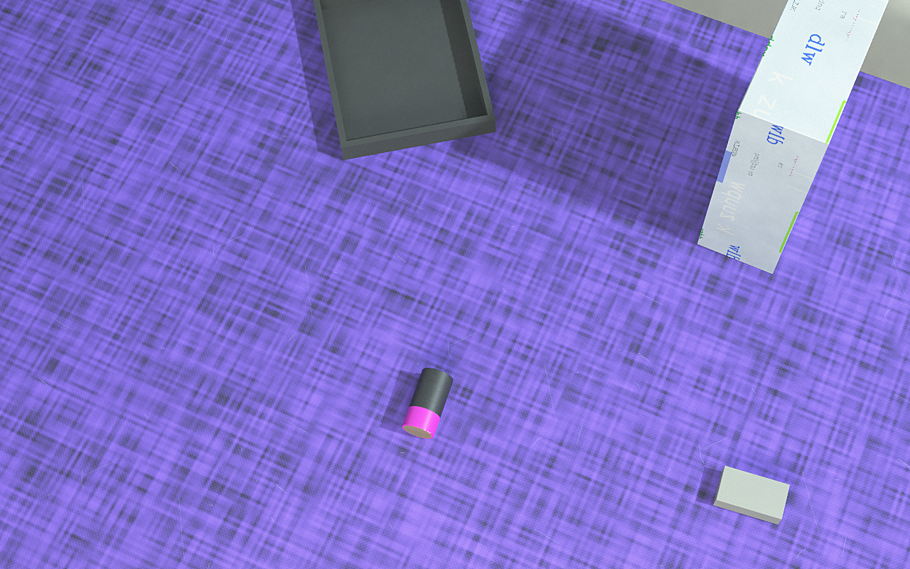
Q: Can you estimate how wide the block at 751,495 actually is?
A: Width-wise, the block at 751,495 comes in at 31 mm.
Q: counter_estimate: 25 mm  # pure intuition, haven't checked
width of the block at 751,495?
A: For the block at 751,495, the width is 31 mm.
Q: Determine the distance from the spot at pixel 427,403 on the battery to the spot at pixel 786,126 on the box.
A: A straight line from the spot at pixel 427,403 on the battery to the spot at pixel 786,126 on the box would be 344 mm long.
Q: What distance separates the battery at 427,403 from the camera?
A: The camera is separated from the battery at 427,403 by 1102 mm.
